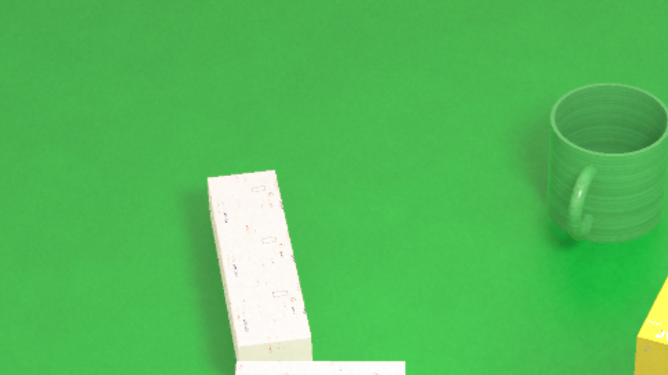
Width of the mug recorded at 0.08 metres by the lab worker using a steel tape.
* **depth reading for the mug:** 1.56 metres
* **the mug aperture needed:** 0.08 metres
